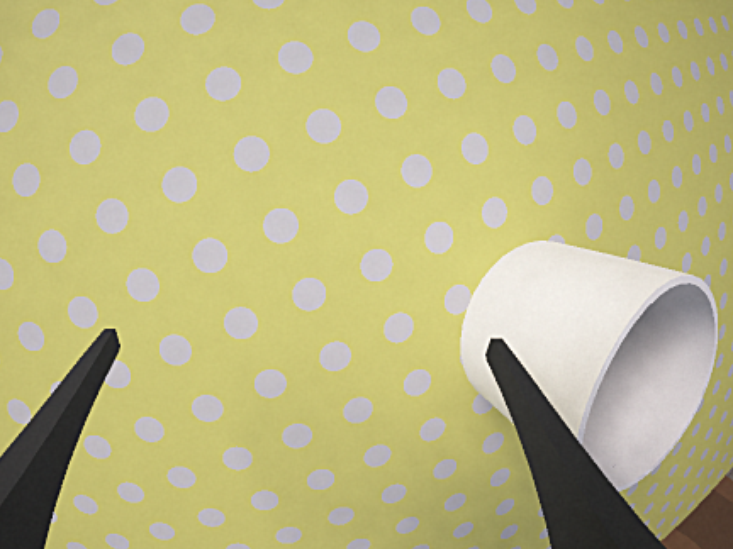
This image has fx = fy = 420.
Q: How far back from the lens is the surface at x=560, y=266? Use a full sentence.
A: The depth at the surface at x=560, y=266 is 6.4 in.
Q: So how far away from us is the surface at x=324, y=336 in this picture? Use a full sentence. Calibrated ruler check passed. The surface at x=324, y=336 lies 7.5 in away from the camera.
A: The camera sees the surface at x=324, y=336 at a depth of 7.5 in.
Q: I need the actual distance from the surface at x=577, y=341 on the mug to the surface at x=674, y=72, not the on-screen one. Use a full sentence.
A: The distance from the surface at x=577, y=341 on the mug to the surface at x=674, y=72 is 9.4 in.
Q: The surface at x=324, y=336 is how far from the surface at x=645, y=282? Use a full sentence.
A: The distance from the surface at x=645, y=282 to the surface at x=324, y=336 is 5.4 in.
